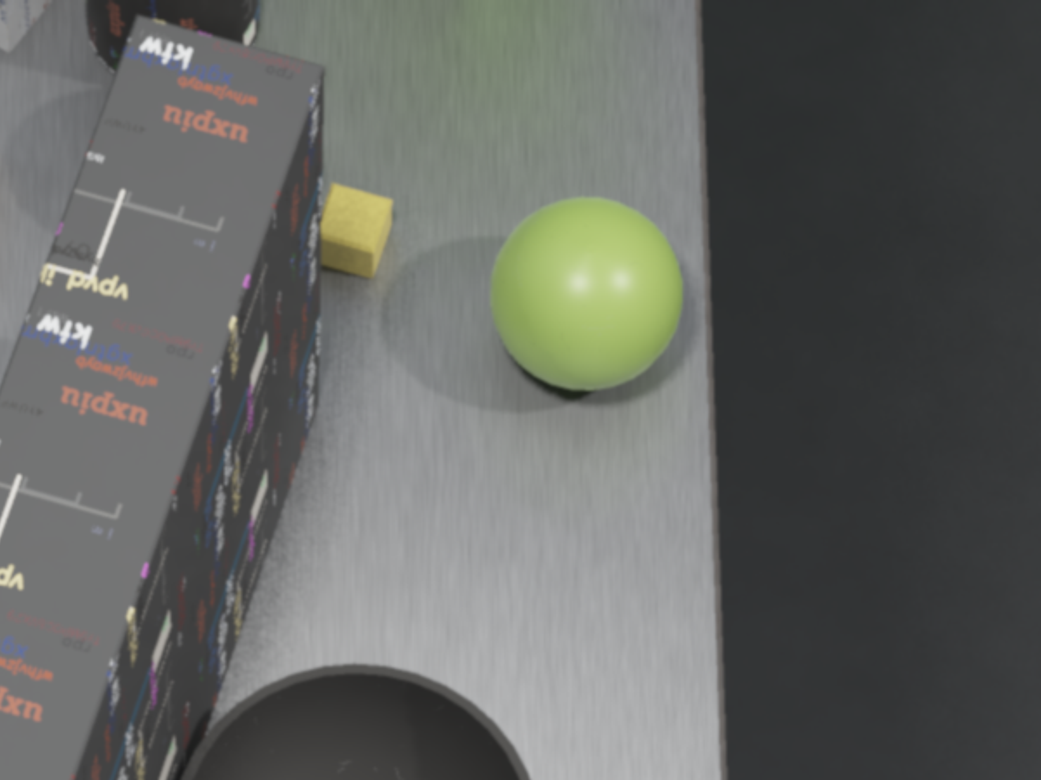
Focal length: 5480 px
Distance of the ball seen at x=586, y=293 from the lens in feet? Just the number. 5.2
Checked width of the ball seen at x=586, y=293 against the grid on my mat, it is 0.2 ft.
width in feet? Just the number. 0.2
